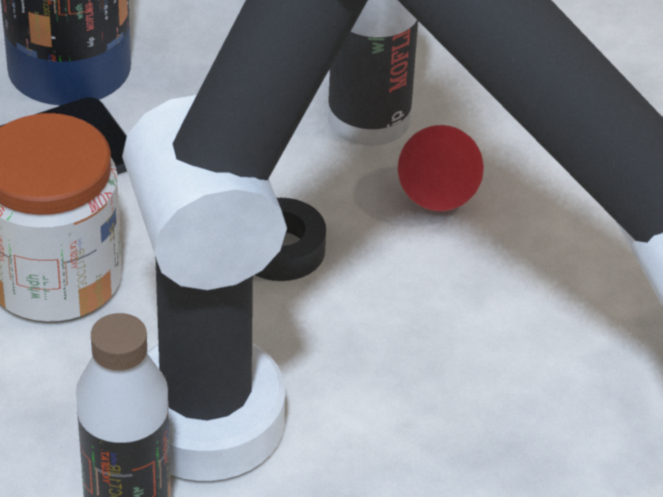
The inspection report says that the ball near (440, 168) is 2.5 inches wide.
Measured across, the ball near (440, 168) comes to 2.5 inches.
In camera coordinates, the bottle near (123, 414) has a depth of 51.9 inches.
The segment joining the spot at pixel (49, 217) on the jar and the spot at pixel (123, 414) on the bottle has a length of 8 inches.
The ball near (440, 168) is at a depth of 62.4 inches.
